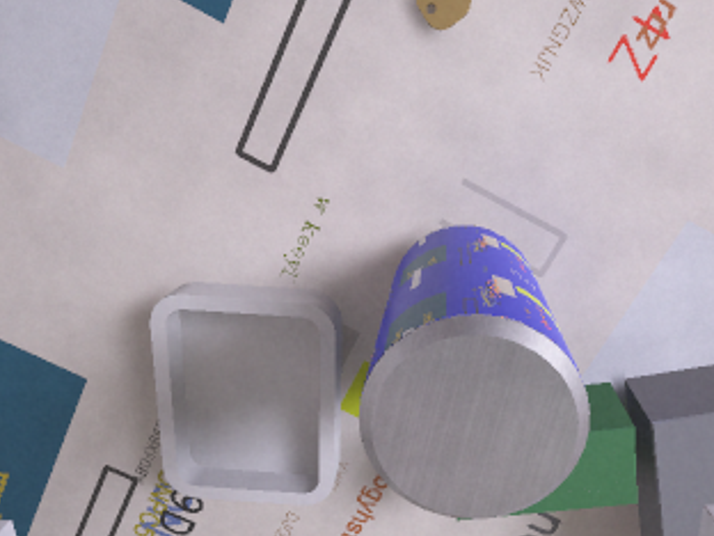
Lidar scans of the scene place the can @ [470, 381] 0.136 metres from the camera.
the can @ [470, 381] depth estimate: 0.136 metres
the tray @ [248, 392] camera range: 0.258 metres
